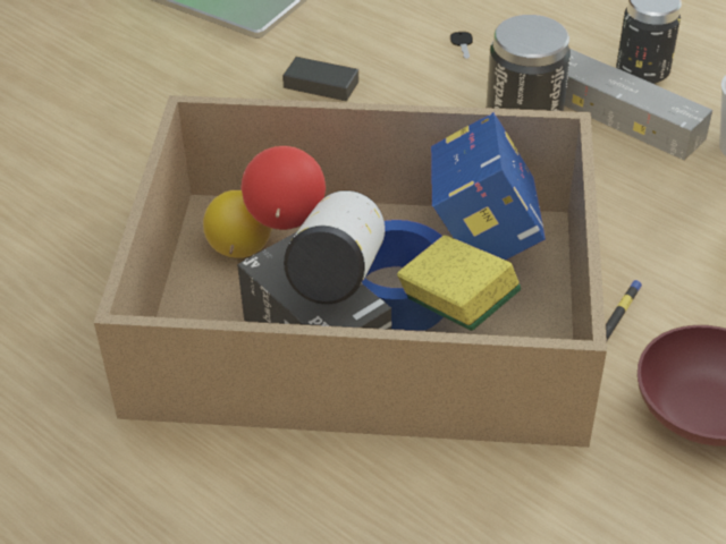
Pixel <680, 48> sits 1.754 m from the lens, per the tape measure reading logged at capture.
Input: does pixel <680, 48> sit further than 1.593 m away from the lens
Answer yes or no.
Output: Yes.
